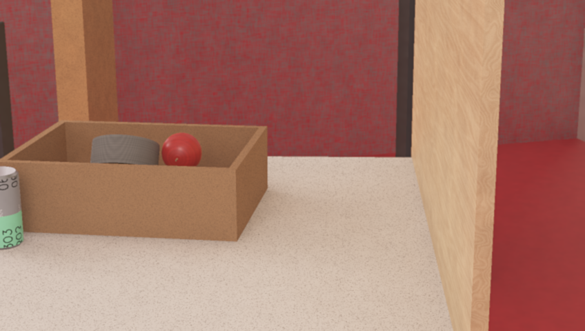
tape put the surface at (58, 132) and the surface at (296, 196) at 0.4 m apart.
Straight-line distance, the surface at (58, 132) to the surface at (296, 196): 0.4 m.
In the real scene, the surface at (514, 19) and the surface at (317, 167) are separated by 2.83 m, point to point.
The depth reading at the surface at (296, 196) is 1.69 m.
